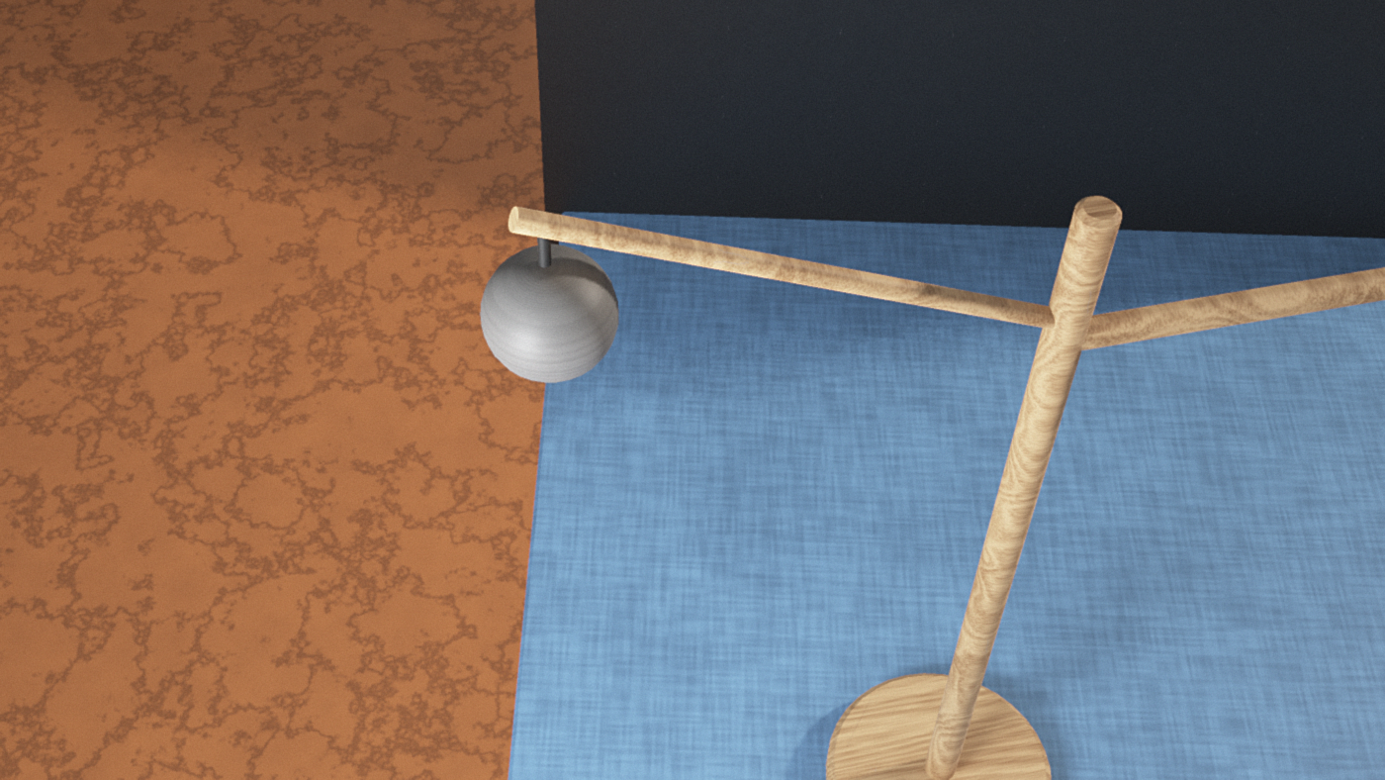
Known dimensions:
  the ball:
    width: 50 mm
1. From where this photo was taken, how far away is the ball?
621 mm.
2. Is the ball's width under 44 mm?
No.
